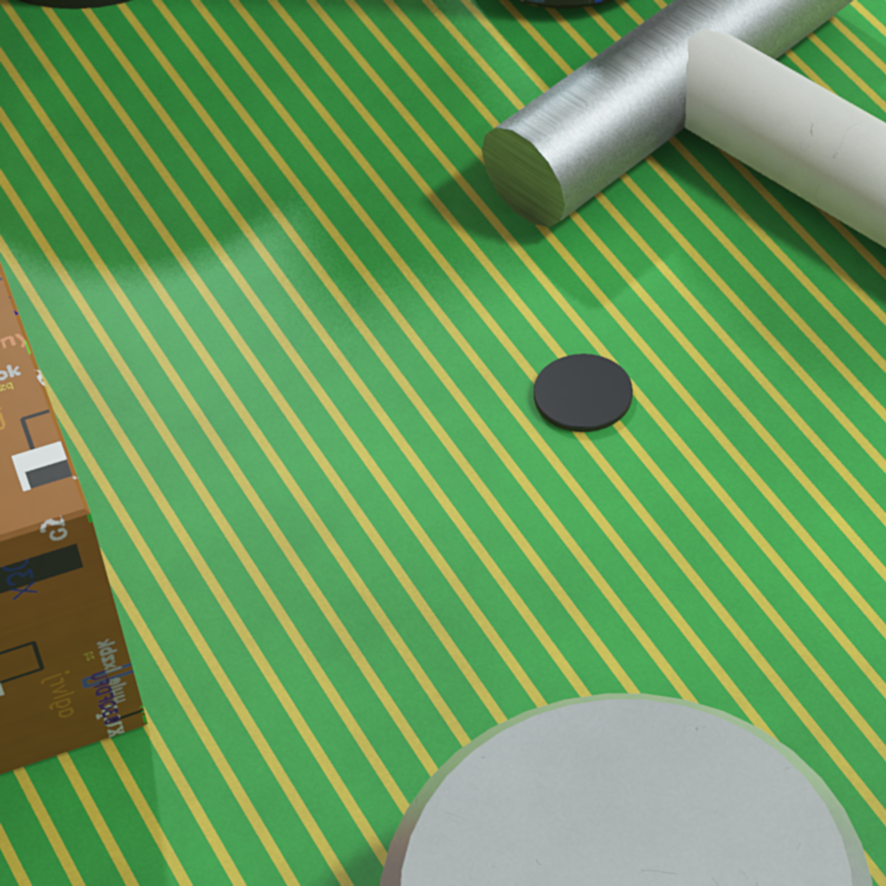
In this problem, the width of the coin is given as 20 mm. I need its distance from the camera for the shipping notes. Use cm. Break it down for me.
Real size = 2.0 cm (as stated)
Edges: (534, 392), (632, 392)
Size in pixels = 632 - 534 = 98 px
Focal length ≈ 2300 px
Distance = focal length × real size / size in pixels = 2300 × 2.0 / 98 = 46.9 cm
